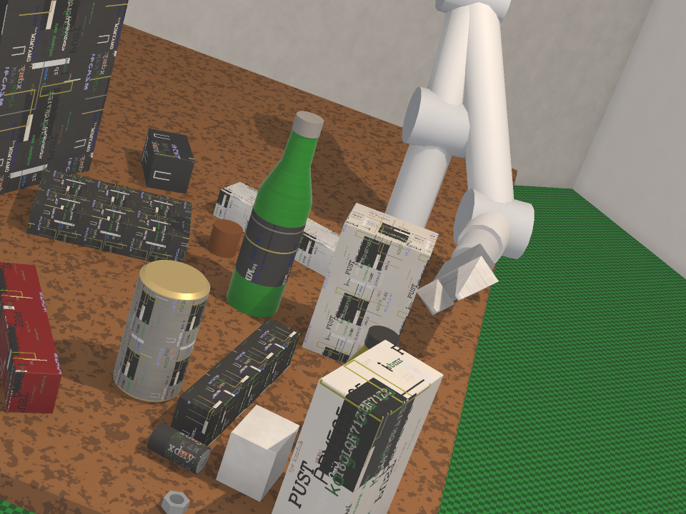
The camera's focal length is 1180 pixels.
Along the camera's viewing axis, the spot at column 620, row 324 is 3901 millimeters out.
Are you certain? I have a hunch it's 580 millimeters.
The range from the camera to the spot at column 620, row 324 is 3901 millimeters.
